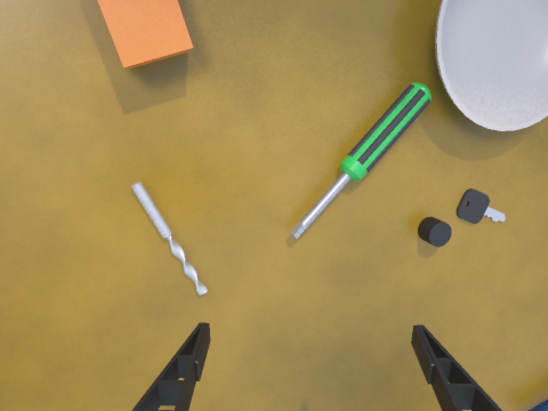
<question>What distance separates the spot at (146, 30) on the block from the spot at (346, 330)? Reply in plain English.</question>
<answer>Looks like 23.8 cm.</answer>
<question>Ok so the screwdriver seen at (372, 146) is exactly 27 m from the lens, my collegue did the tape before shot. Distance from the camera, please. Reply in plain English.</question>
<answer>That 27 m doesn't fit this picture. I'd estimate 26.9 cm.</answer>
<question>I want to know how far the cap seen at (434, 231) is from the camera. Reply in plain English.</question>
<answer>Its depth is about 30.1 cm.</answer>
